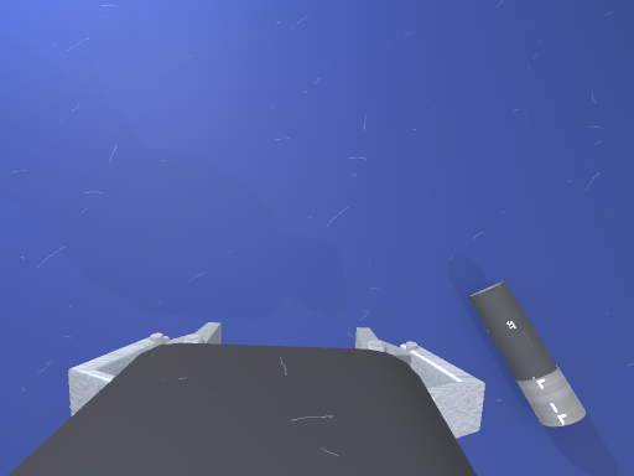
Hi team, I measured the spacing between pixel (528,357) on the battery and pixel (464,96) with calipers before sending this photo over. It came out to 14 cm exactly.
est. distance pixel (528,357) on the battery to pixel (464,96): 14 cm
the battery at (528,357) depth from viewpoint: 12 cm
